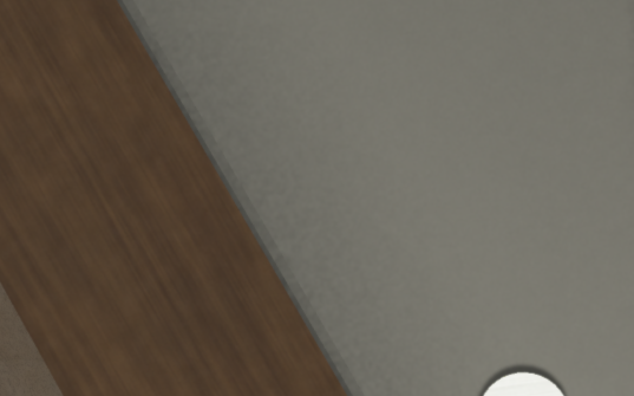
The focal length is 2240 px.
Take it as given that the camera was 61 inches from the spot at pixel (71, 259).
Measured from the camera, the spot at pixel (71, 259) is 61 inches away.
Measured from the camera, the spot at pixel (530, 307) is 23 inches away.
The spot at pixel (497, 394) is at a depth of 23 inches.
